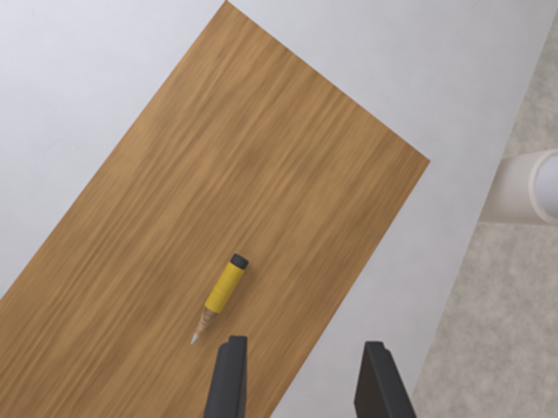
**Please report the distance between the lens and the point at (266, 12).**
33cm

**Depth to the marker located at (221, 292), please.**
30.5cm

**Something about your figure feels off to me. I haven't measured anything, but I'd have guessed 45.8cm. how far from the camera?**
30.5cm

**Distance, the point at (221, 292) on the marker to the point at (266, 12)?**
28.2cm

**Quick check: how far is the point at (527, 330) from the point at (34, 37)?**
180.5cm

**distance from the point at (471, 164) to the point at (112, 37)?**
39.7cm

